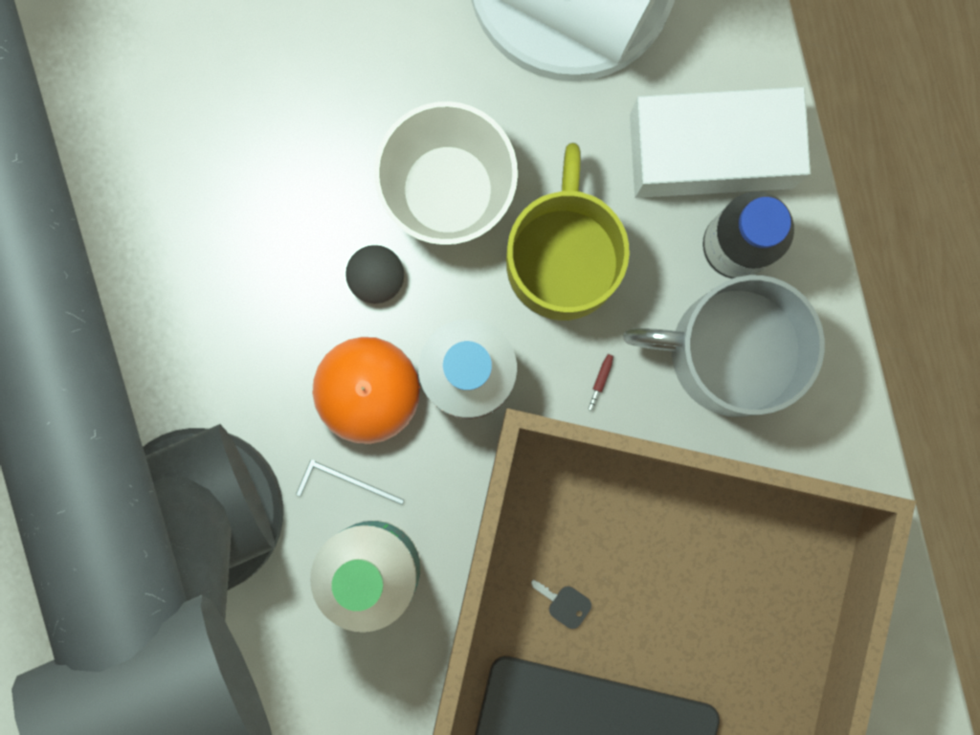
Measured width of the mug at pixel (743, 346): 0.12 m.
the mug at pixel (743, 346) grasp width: 0.12 m
